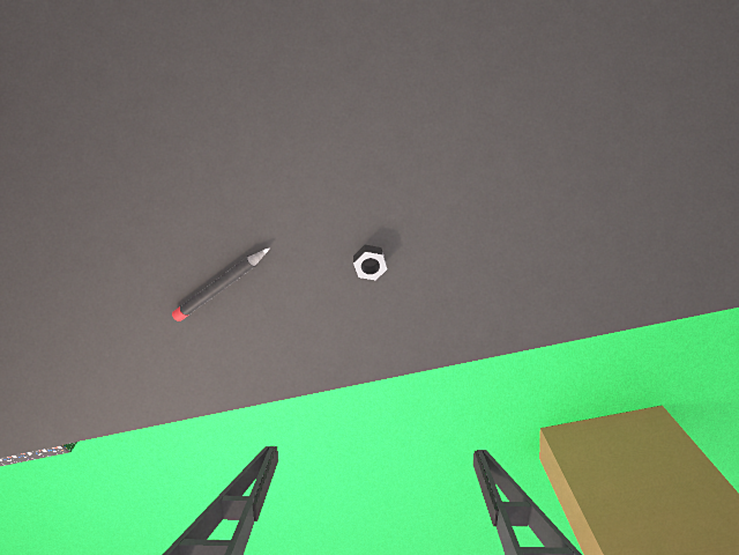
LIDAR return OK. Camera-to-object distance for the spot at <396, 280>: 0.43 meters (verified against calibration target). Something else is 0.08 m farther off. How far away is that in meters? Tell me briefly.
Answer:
That would be 0.51 m.
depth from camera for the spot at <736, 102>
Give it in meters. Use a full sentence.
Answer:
In camera coordinates, the spot at <736, 102> has a depth of 0.345 m.
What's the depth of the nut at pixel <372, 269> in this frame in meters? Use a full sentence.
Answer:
In camera coordinates, the nut at pixel <372, 269> has a depth of 0.411 m.
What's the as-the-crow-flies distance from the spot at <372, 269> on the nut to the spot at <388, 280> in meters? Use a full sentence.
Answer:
The straight-line distance between the spot at <372, 269> on the nut and the spot at <388, 280> is 0.028 m.
